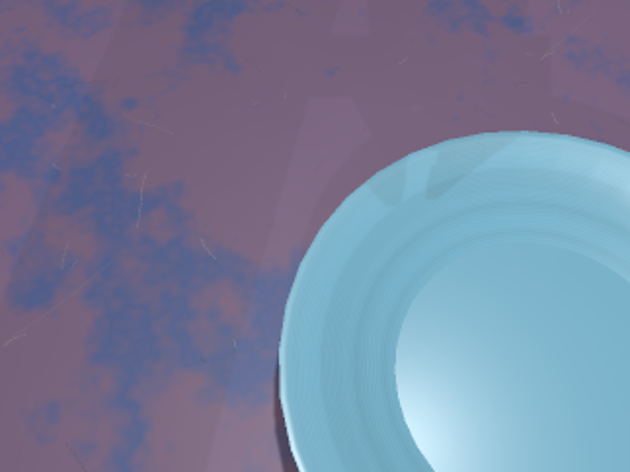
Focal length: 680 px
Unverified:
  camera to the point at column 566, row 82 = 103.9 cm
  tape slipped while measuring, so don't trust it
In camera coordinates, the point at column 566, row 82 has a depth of 32 cm.
